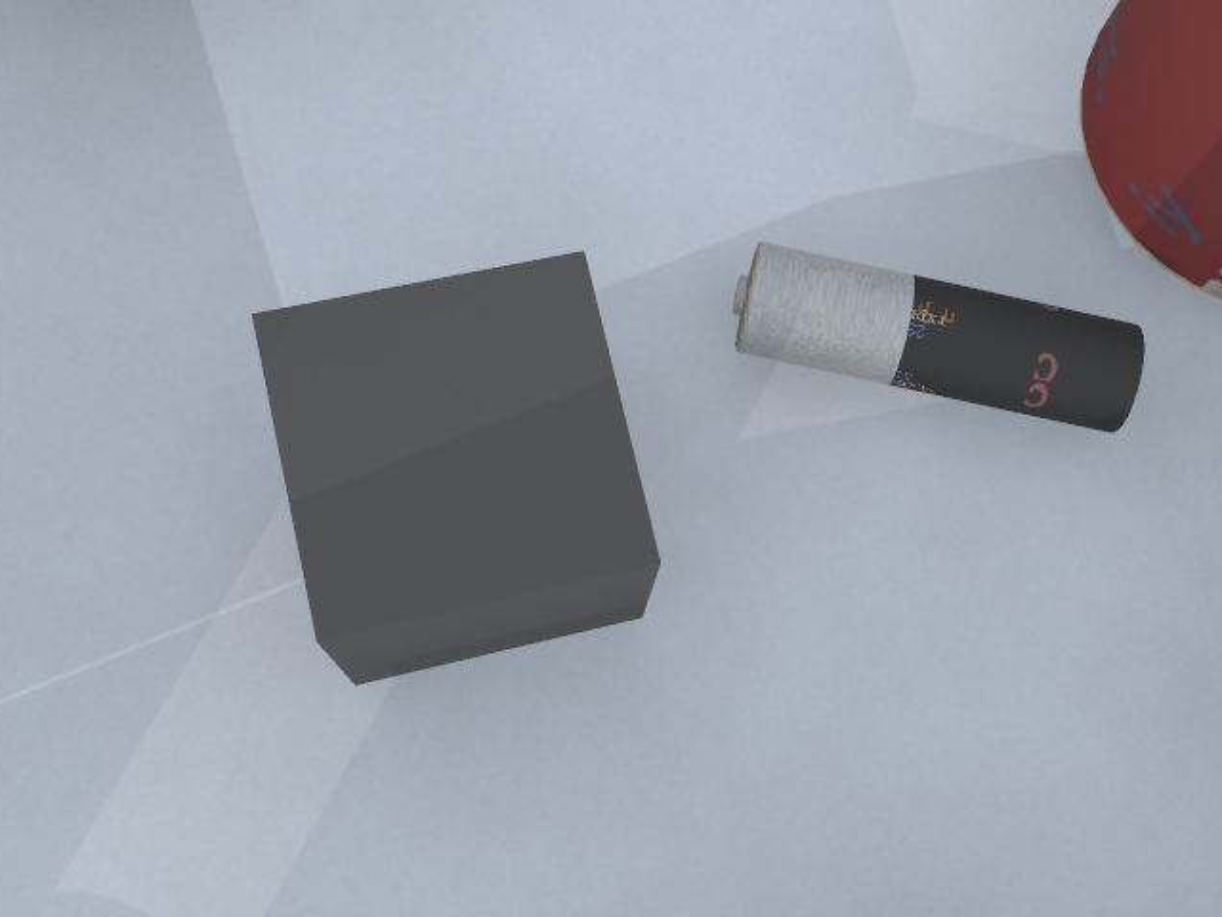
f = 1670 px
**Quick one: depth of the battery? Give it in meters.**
0.205

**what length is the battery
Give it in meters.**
0.051

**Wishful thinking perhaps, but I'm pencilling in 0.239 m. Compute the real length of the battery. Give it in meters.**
0.051

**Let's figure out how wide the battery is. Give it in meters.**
0.014

